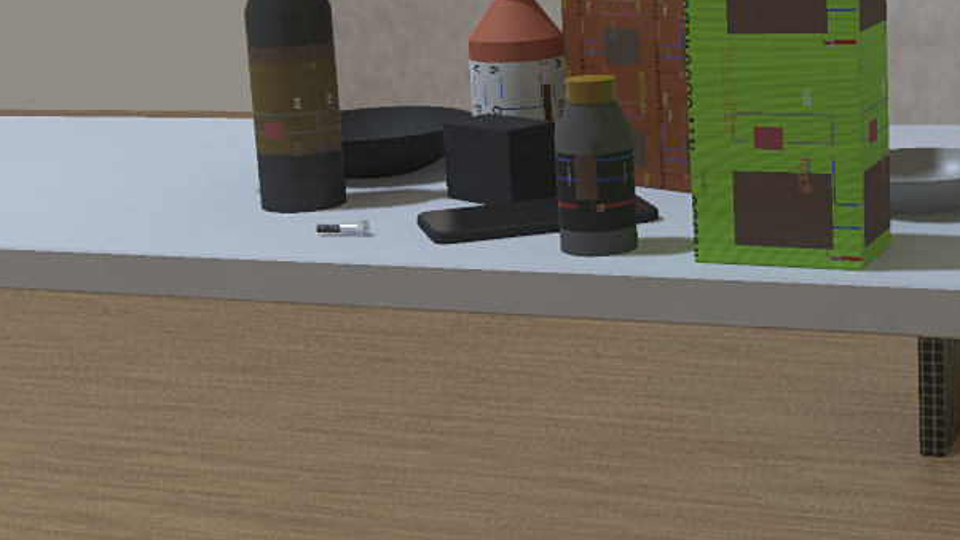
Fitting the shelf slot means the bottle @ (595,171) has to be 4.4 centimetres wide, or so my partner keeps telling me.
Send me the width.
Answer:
approx. 4.6 centimetres
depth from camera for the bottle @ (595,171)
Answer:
approx. 111.8 centimetres
